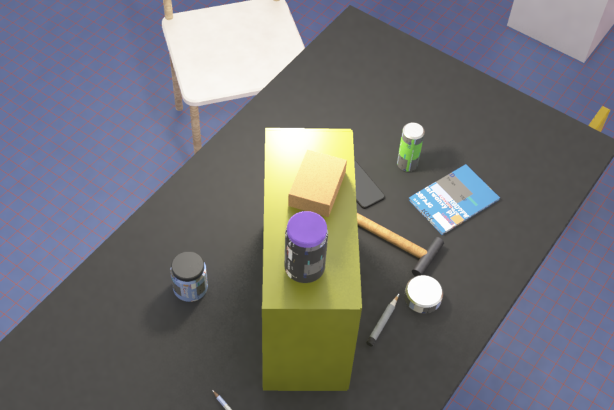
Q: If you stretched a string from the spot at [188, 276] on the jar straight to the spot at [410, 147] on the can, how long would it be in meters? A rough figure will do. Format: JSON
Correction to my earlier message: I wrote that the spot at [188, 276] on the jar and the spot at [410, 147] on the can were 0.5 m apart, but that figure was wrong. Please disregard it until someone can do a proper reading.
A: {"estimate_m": 0.6}
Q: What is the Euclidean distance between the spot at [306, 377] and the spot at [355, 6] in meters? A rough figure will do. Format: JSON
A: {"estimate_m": 2.3}
